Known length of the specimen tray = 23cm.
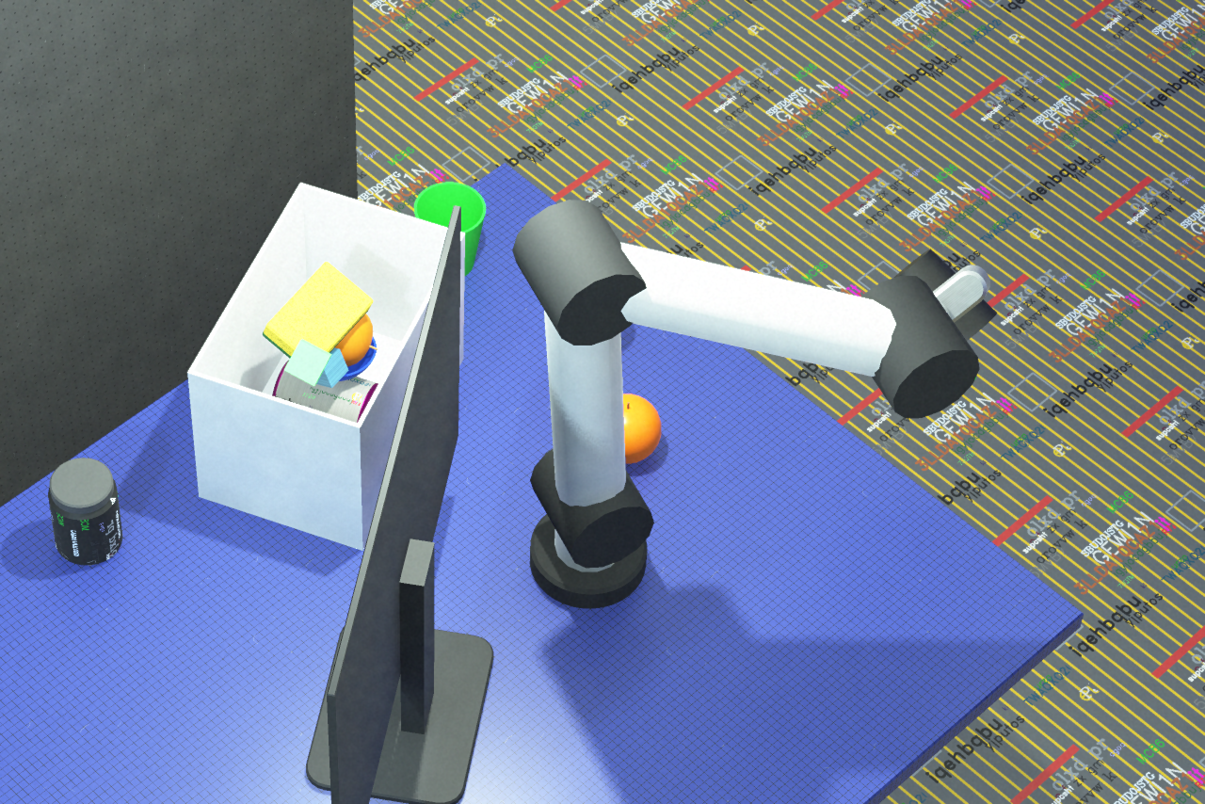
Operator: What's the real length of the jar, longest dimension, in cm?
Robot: My estimate is 12cm.
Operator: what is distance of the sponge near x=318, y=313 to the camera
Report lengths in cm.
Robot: Somewhere near 355cm.
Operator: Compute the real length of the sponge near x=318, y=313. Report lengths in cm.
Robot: Roughly 11cm.
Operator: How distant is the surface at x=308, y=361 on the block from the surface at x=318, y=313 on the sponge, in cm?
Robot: Roughly 8cm in a straight line.
